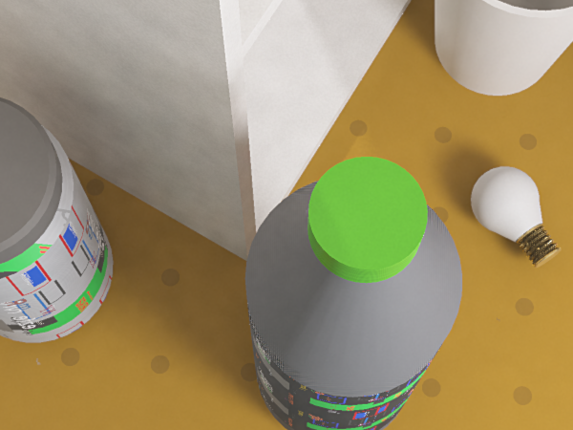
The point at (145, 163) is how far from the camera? Approximately 45.5 cm
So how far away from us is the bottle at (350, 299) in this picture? Approximately 31.4 cm
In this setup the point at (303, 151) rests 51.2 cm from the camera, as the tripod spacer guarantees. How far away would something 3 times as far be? 153.6 cm
